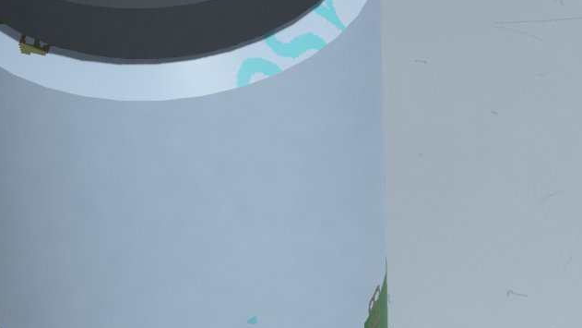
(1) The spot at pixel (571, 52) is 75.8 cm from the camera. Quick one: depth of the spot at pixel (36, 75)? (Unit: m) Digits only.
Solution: 0.563
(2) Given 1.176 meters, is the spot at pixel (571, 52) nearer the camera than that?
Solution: yes
